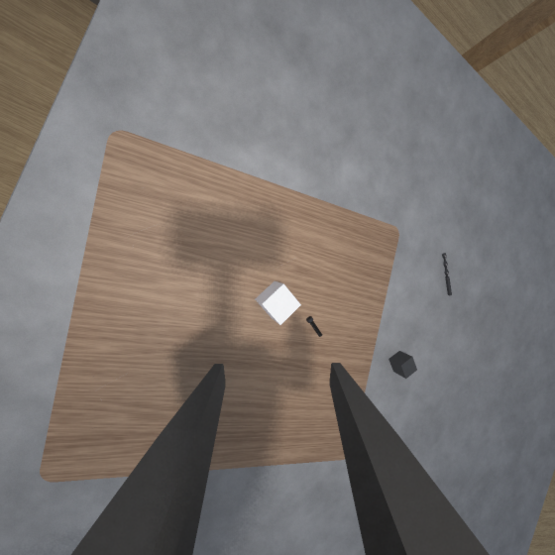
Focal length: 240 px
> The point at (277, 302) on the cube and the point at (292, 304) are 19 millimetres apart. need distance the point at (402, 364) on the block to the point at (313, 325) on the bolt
approximately 160 millimetres
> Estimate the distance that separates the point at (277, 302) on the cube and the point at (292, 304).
19 millimetres
